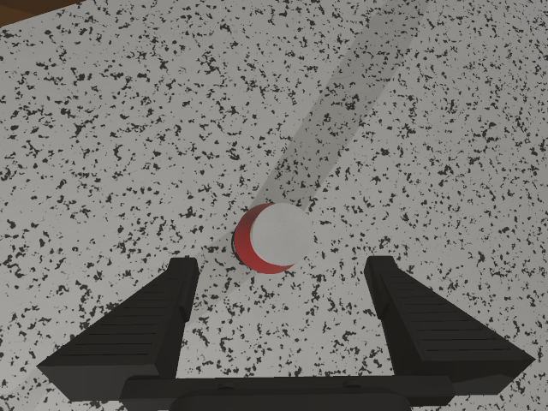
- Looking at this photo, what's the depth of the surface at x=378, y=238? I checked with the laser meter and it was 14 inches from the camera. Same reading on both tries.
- 14 inches.
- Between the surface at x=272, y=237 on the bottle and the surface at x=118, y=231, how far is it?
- 8 inches.
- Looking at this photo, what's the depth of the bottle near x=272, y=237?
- 7 inches.
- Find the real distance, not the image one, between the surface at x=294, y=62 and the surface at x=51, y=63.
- 10 inches.
